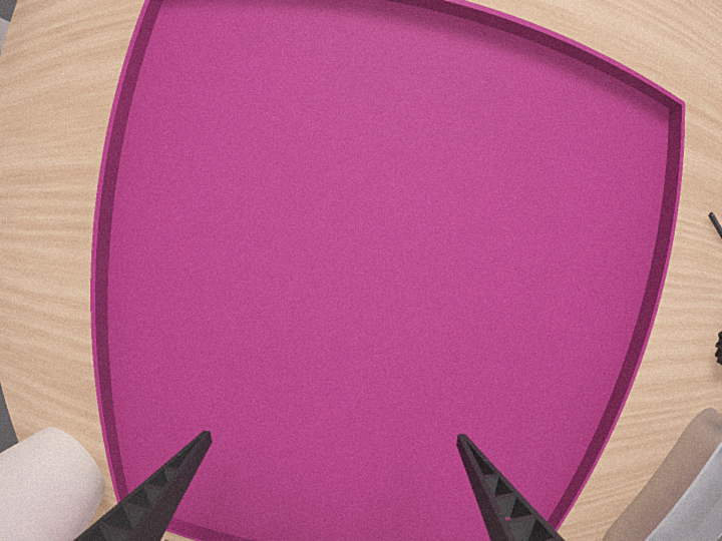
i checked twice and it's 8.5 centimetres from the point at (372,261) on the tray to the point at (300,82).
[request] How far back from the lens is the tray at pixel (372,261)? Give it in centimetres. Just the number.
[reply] 15.7
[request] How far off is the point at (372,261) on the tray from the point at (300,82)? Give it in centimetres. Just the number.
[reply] 8.5
